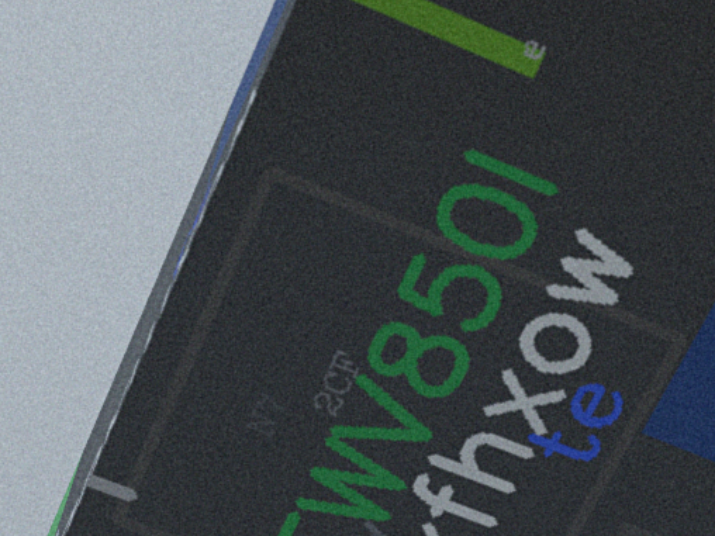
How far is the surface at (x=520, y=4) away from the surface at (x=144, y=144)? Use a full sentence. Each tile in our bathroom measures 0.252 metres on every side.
The Euclidean distance from the surface at (x=520, y=4) to the surface at (x=144, y=144) measures 0.275 metres.
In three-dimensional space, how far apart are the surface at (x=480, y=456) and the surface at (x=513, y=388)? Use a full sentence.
Measured point to point, the surface at (x=480, y=456) and the surface at (x=513, y=388) are 0.008 metres apart.
